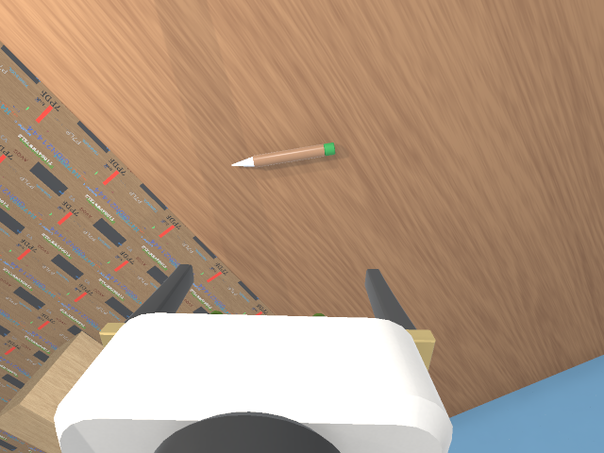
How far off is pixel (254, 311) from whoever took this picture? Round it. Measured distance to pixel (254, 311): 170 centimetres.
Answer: You said it's 170 centimetres.
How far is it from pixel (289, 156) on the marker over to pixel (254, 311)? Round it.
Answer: Straight line: 142 centimetres.
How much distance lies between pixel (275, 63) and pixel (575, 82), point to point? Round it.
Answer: It comes to 39 centimetres.
